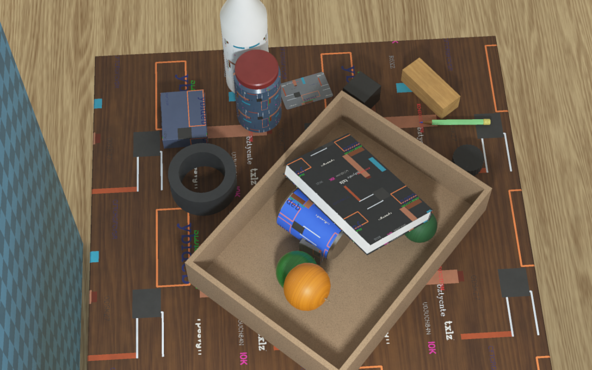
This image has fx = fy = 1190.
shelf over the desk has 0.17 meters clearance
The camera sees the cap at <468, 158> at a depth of 2 meters.
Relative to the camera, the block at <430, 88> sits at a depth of 2 meters.
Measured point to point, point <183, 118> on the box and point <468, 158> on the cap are 0.5 meters apart.
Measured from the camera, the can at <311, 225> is 1.9 meters away.
